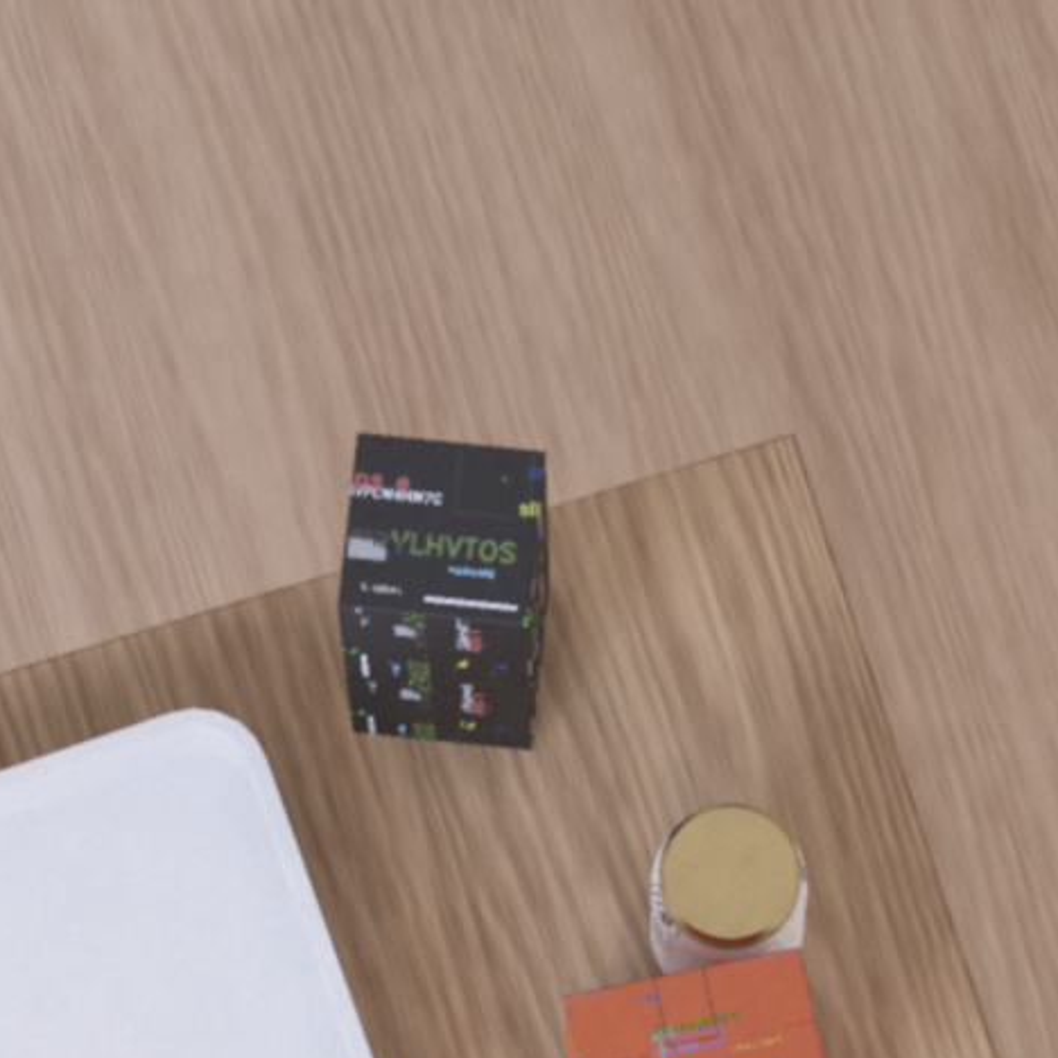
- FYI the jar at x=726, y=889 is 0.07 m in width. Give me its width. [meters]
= 0.07
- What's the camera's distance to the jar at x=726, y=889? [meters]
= 4.26
